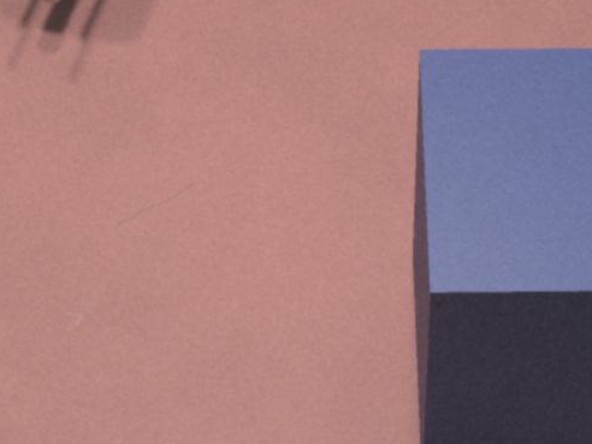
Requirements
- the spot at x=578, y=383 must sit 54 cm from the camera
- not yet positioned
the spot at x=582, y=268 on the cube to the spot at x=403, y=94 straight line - 11 cm
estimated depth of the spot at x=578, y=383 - 55 cm
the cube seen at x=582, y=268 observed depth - 54 cm
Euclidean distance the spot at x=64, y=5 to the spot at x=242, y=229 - 7 cm
